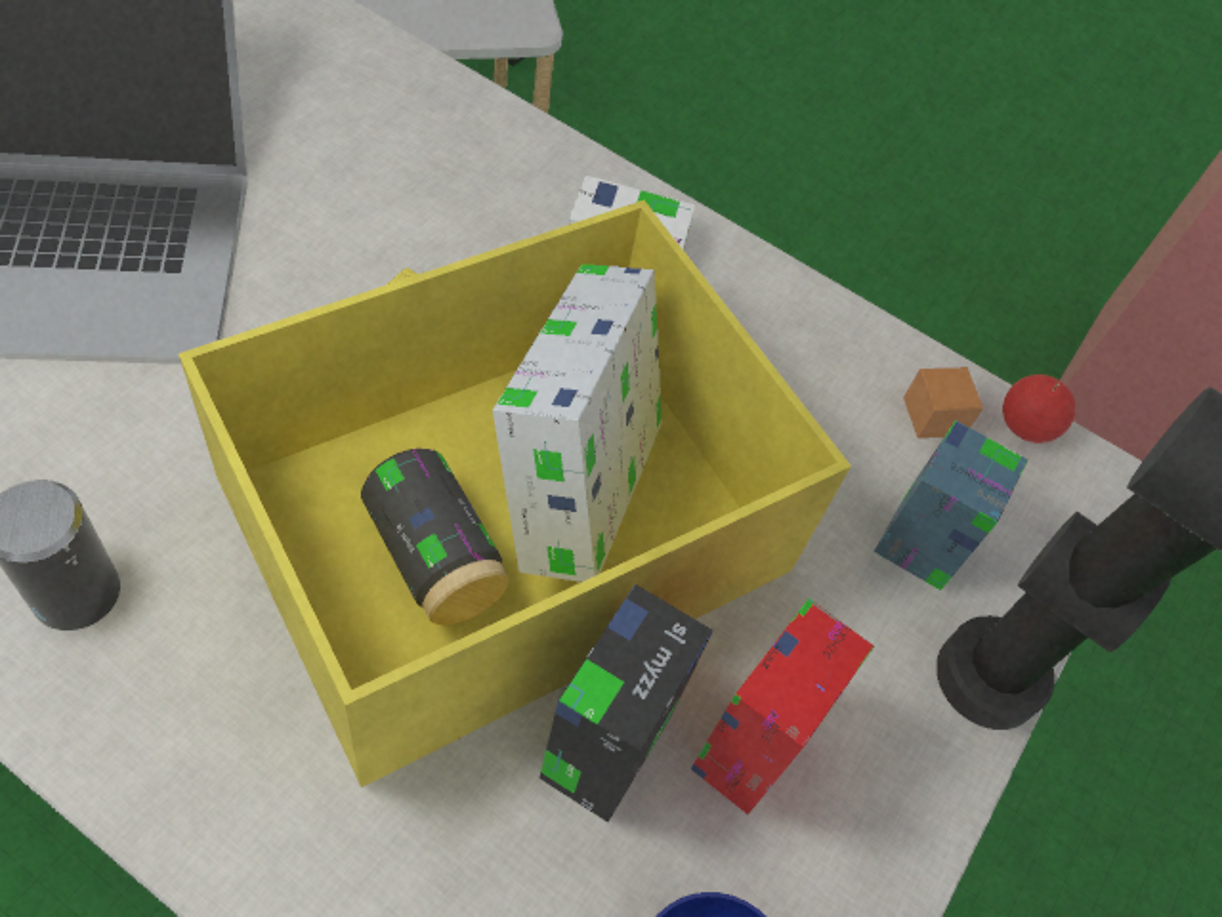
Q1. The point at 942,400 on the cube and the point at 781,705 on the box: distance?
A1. Around 420 millimetres

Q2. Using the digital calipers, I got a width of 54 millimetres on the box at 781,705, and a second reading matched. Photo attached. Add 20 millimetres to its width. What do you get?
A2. 74 millimetres

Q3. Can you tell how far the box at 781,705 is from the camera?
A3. Around 742 millimetres

